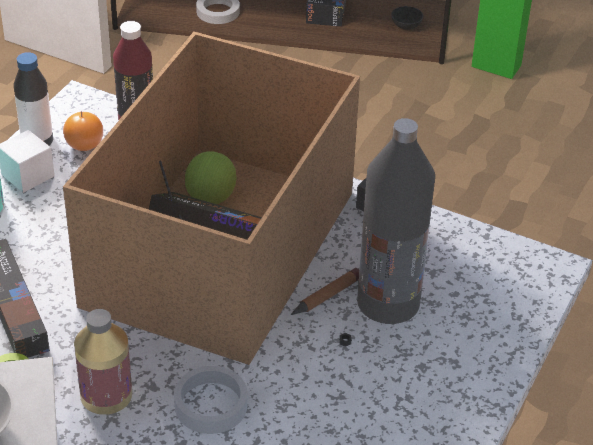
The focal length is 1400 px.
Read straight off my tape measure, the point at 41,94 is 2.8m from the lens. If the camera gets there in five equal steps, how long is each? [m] 0.56
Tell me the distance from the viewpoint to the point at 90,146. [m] 2.85
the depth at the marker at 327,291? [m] 2.57
